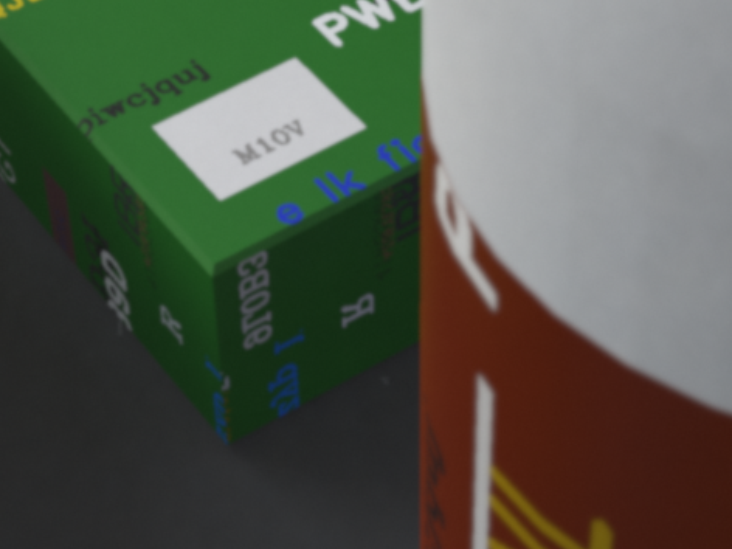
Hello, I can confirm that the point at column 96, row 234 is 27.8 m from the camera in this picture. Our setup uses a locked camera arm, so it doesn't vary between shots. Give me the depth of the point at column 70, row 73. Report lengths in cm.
approximately 27.1 cm
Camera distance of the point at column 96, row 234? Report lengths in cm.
27.8 m can't be right. It looks like about 27.8 cm.
